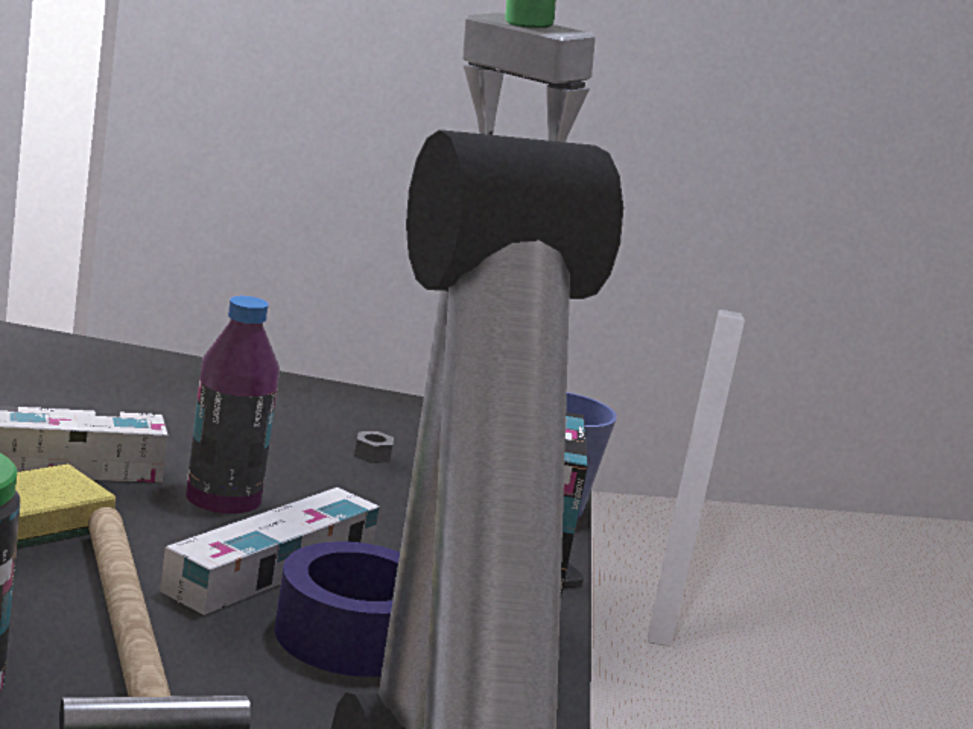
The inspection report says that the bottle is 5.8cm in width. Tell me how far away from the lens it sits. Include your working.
Actual size ≈ 5.8 cm (from the question)
Opposite edges: (198, 400), (272, 409)
Apparent size = sqrt((272 - 198)^2 + (409 - 400)^2) = 75 px
Focal length ≈ 1700 px
Distance = focal length * actual size / apparent size = 1700 * 5.8 / 75 = 131.5 cm
